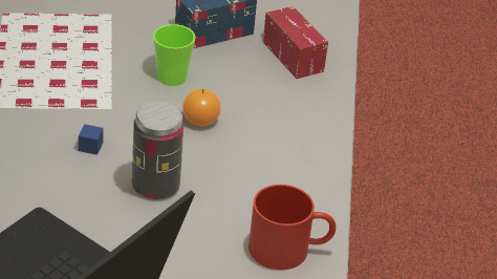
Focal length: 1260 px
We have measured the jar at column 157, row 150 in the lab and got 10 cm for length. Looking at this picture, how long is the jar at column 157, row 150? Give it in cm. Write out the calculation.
True size = 10.0 cm (your figure)
So the length is 10.0 cm.
